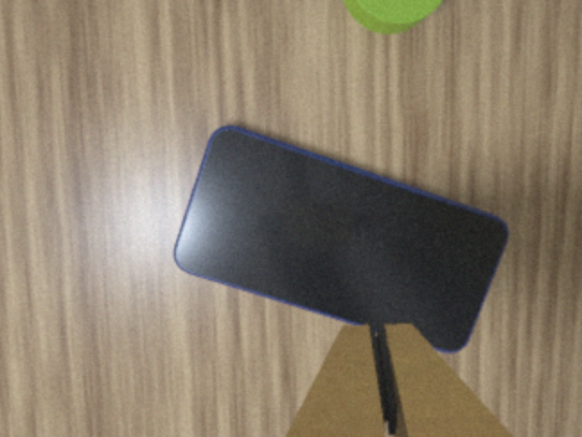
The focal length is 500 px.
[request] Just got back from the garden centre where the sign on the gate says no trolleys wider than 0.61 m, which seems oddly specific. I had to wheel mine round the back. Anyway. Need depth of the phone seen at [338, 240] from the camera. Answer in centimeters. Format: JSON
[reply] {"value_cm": 22.3}
